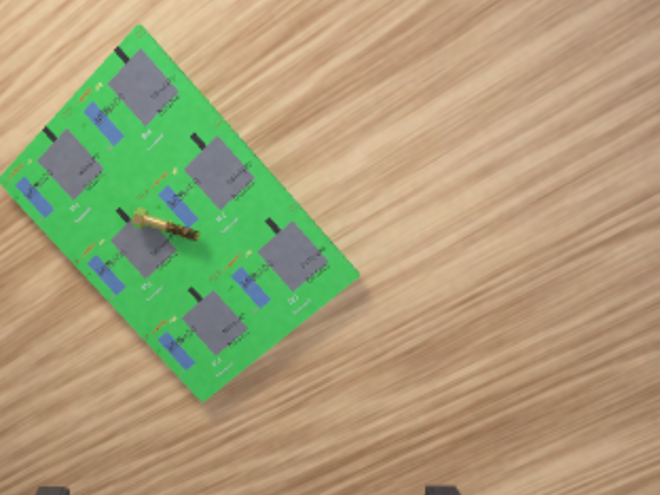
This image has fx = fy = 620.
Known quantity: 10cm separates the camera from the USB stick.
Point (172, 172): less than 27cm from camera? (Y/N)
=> N.
